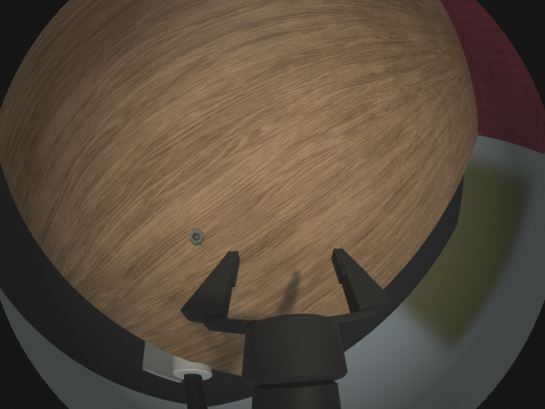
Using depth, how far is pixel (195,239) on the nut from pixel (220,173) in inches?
About 2.8 inches.
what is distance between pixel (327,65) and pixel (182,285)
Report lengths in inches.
About 12.2 inches, straight-line.
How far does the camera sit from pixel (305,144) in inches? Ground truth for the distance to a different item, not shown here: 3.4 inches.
It's 7 inches away.
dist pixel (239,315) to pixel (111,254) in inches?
~7.6 inches
